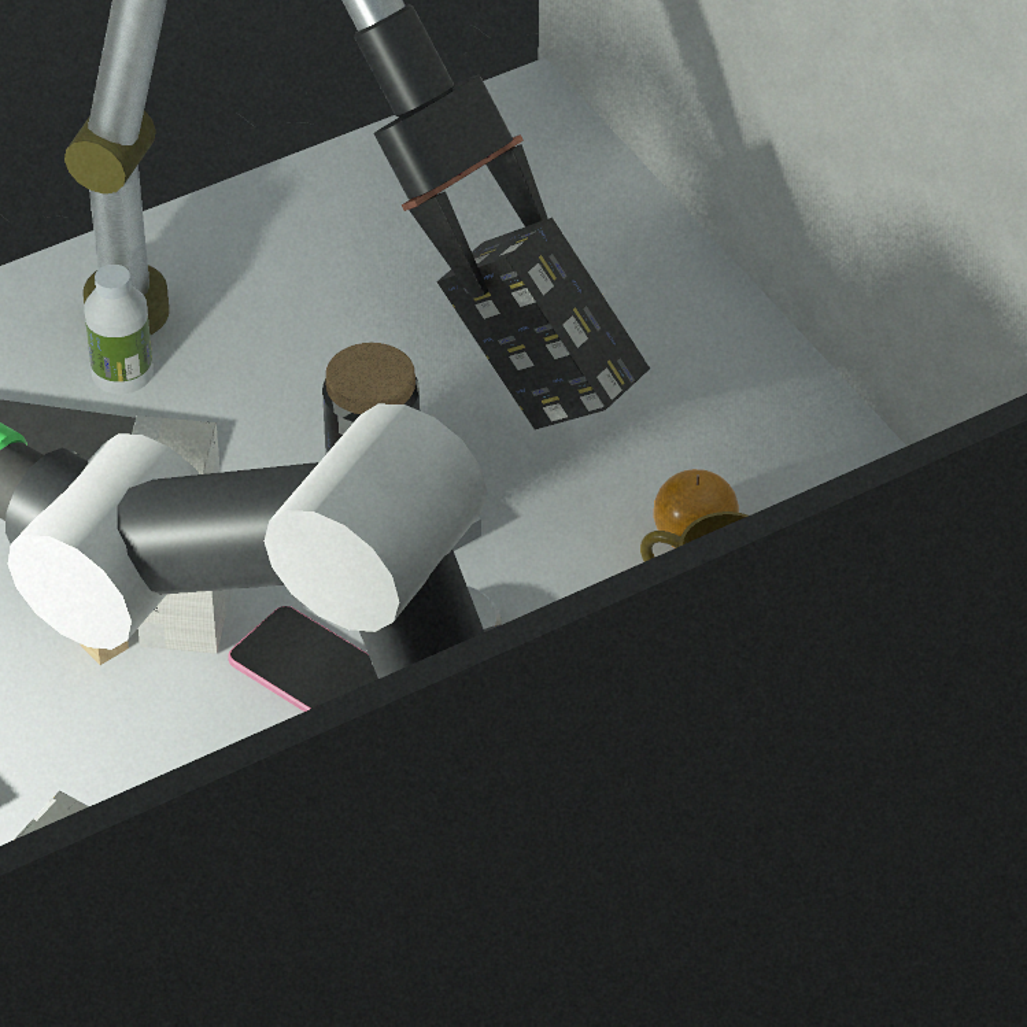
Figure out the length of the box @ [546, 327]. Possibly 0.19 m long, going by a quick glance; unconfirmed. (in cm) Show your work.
Distance ~ 300.9 cm
Opposite edges: (488, 240), (600, 411)
Span in the image = sqrt((600 - 488)**2 + (411 - 240)**2) = 204 px
Focal length ~ 3660 px
Physical span = distance * span in the image / focal length = 300.9 * 204 / 3660 = 16.8 cm
